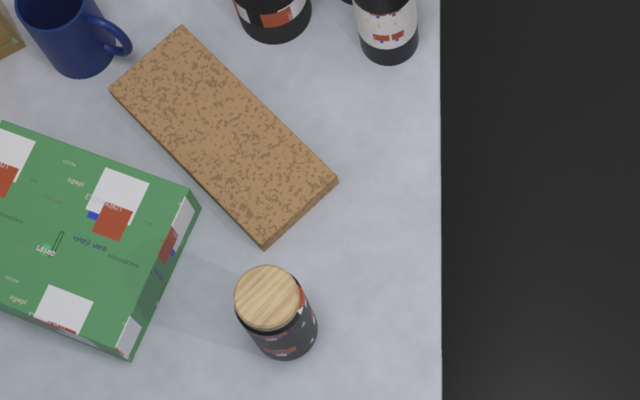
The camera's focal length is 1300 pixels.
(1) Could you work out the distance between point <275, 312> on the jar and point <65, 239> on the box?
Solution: 24.2 centimetres.
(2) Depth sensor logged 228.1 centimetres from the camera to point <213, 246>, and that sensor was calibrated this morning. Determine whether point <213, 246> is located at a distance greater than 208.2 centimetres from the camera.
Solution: Yes.
